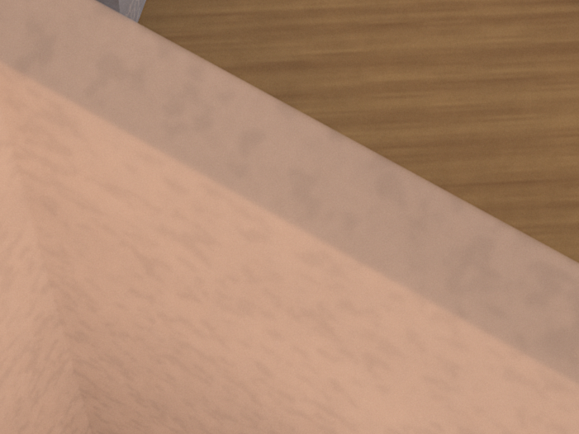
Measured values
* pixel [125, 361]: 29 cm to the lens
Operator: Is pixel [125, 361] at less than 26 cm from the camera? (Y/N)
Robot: N.
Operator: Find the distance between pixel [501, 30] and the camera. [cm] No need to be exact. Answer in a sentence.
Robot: The depth is 44 cm.
